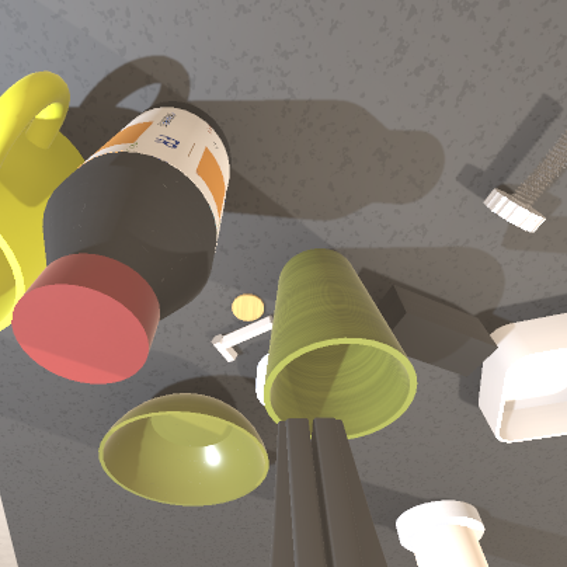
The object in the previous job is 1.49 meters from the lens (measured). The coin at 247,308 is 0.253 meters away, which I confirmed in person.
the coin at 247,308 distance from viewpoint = 0.253 meters
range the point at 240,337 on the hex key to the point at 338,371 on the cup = 0.074 meters
